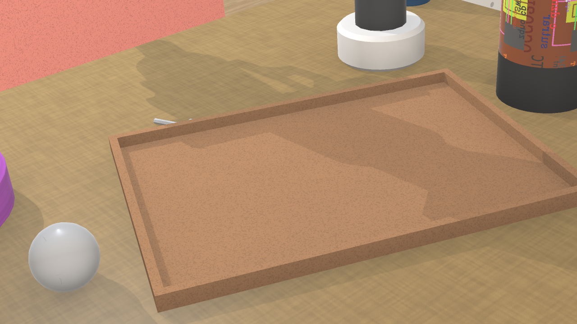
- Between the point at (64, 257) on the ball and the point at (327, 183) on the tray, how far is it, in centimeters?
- roughly 19.9cm
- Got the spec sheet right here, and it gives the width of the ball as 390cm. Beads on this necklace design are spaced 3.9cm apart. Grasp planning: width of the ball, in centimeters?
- Roughly 4.2cm. The 390cm figure must have the wrong number or unit.
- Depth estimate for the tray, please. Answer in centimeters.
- roughly 60.5cm
